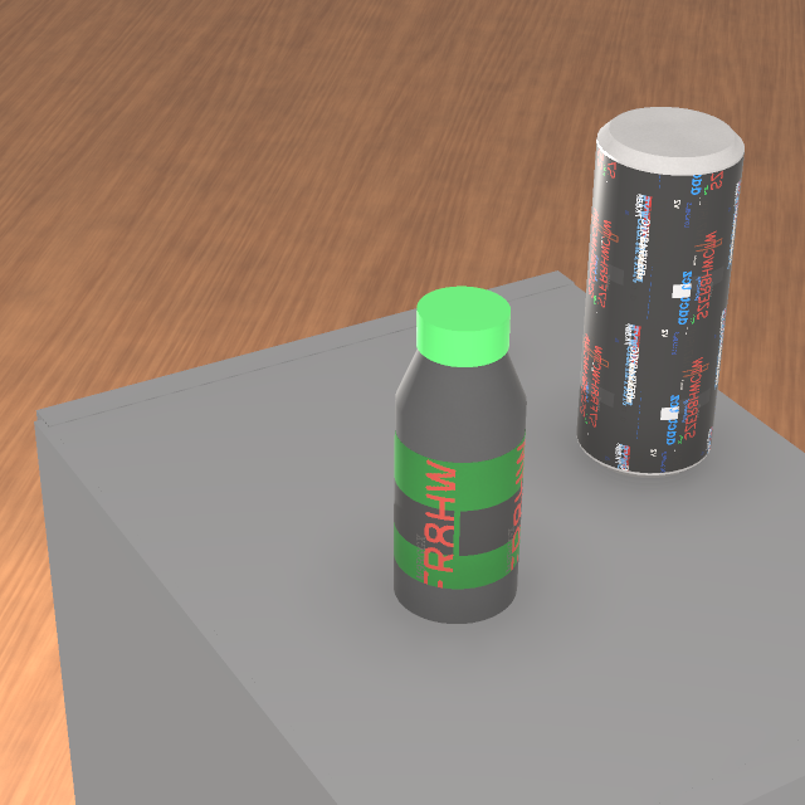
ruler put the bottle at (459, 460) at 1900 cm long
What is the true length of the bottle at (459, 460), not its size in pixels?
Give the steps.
1900 cm can't be right, so I'll go by the picture.
Depth ≈ 62.7 cm
Edge pixels: (457, 623), (462, 287)
Size in pixels = √((462 − 457)² + (623 − 287)²) = 336 px
Focal length ≈ 1890 px
True size = depth × size in pixels ÷ focal length = 62.7 × 336 ÷ 1890 = 11.1 cm
